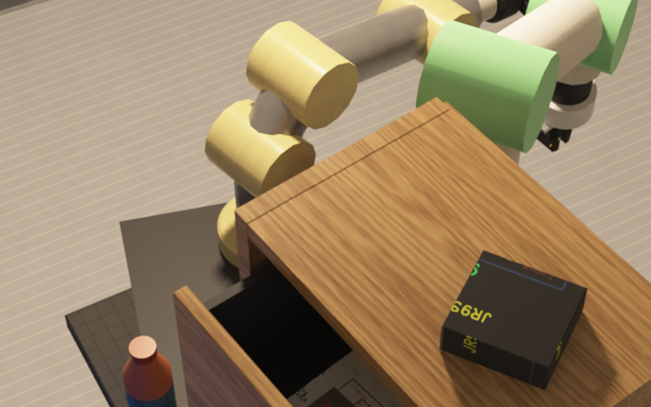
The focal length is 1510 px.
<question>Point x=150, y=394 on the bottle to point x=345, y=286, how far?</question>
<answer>67.7 cm.</answer>
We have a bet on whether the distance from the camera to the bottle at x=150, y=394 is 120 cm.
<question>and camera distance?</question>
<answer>168.6 cm.</answer>
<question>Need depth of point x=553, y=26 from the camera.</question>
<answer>149.4 cm.</answer>
